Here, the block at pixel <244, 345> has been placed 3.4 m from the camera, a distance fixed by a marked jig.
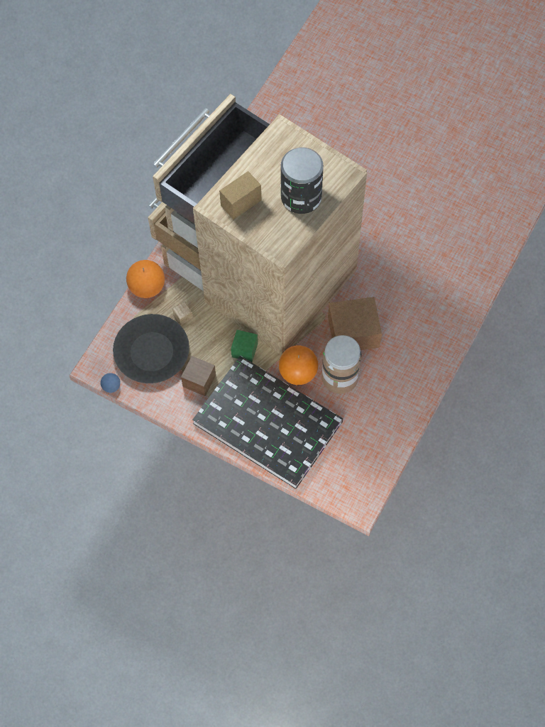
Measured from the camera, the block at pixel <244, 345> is 3.4 m away.
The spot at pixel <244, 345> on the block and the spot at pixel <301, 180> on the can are 0.63 m apart.
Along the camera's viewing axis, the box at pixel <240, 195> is 2.99 m out.
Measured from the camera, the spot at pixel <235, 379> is 3.39 m away.
